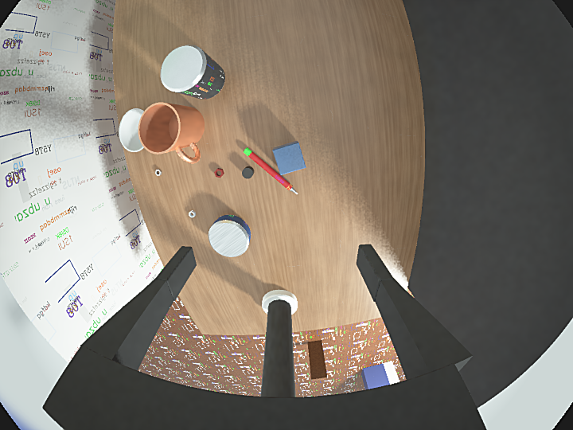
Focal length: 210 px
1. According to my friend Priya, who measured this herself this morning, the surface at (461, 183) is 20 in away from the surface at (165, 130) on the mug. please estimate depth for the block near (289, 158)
around 10.8 in
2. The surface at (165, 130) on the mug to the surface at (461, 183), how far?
20 in
